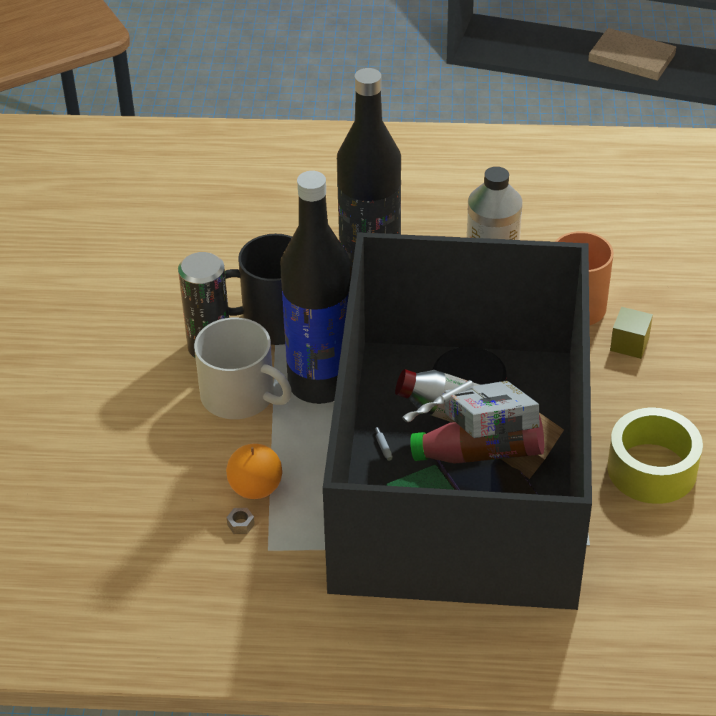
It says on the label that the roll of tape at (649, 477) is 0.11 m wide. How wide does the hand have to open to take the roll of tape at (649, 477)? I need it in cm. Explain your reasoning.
True size = 11.0 cm (your figure)
So the width is 11.0 cm.
